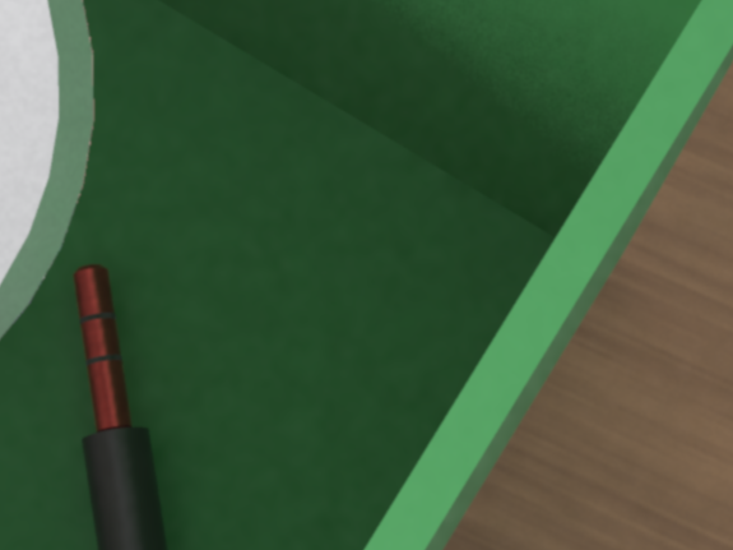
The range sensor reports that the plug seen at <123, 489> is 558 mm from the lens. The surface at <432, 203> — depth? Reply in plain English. The camera is 587 mm from the surface at <432, 203>.
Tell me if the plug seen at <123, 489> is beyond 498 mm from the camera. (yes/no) yes
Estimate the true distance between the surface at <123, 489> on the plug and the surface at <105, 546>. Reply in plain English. It comes to 12 mm.
